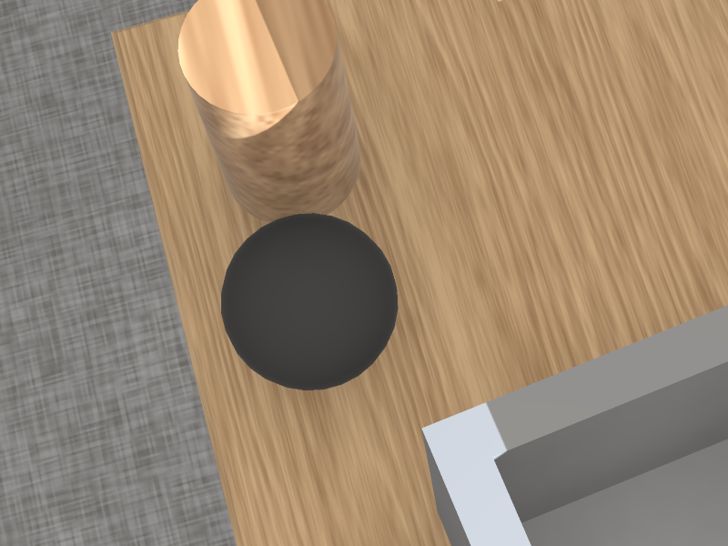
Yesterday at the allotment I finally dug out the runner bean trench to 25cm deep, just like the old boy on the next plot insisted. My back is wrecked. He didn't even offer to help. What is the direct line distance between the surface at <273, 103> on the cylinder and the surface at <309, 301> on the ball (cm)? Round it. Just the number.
5
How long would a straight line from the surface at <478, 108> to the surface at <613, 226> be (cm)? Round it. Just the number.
5
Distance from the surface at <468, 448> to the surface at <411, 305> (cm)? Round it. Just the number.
10
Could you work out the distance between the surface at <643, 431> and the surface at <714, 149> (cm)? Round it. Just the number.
10
